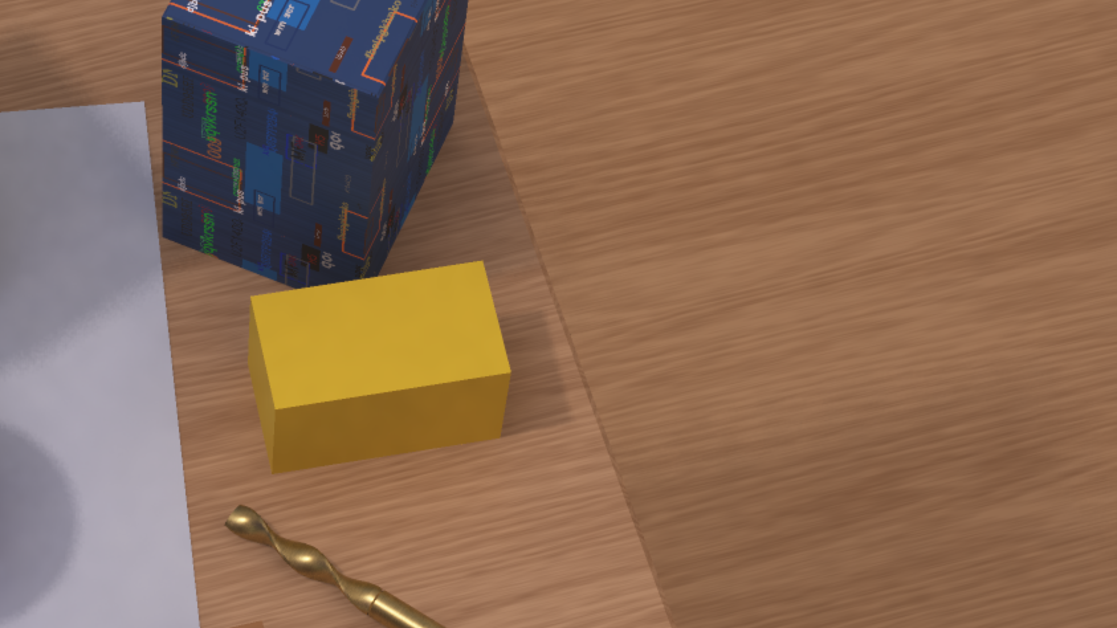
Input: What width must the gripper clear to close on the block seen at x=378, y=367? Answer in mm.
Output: about 73 millimetres
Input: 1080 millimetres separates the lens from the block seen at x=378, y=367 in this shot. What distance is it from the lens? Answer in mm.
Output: 1080 millimetres
